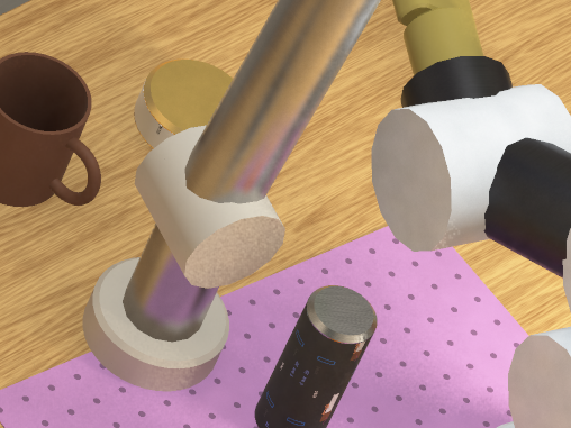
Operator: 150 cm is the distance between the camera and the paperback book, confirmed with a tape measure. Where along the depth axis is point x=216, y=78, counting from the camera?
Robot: Roughly 407 cm
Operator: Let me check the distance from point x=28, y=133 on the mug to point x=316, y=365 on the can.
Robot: Roughly 28 cm
